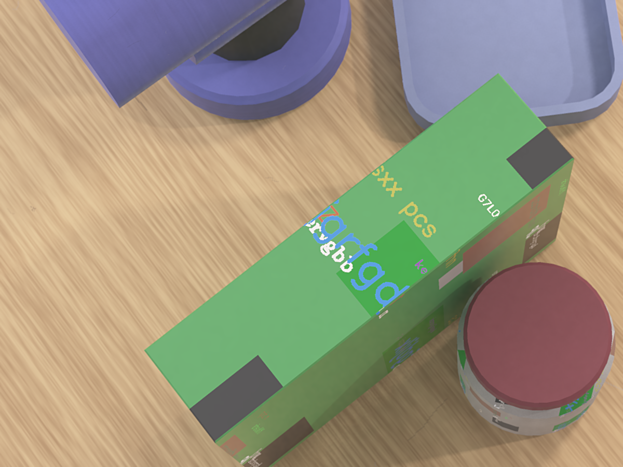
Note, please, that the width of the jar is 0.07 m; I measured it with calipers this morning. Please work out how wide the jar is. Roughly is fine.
0.07 m

